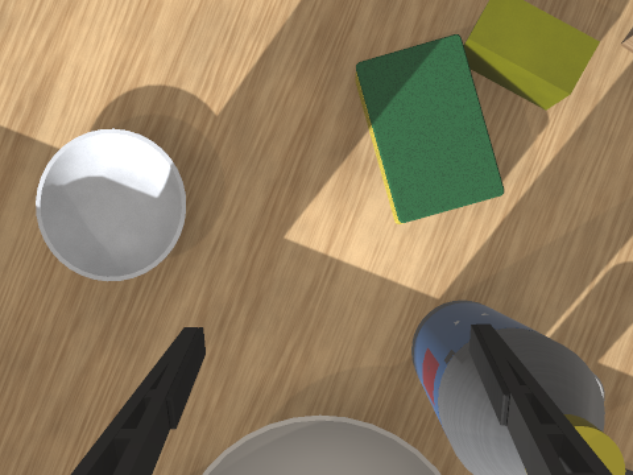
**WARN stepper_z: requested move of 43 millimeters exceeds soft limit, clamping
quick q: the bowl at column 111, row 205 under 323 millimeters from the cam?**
No

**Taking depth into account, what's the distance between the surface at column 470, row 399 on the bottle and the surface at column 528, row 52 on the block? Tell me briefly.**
Around 218 millimeters, point to point.

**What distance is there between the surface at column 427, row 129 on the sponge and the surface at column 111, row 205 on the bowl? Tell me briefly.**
About 220 millimeters apart.

